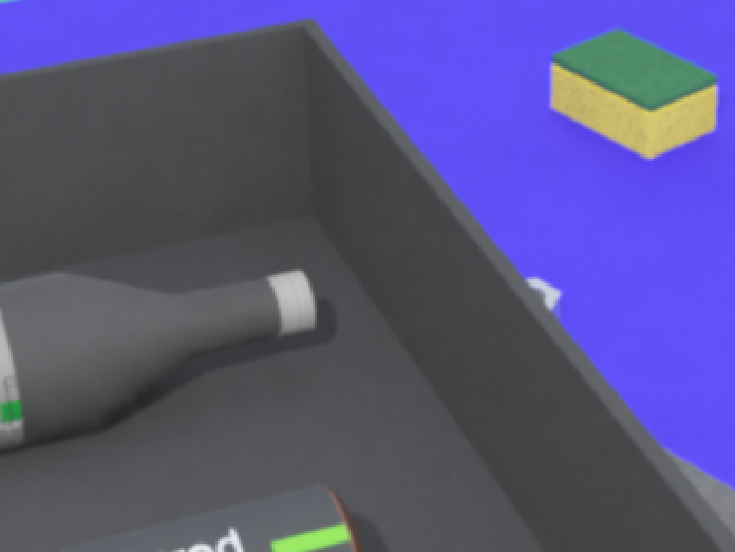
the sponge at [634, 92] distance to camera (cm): 130.5
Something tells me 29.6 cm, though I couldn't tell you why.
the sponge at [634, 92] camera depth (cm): 130.5
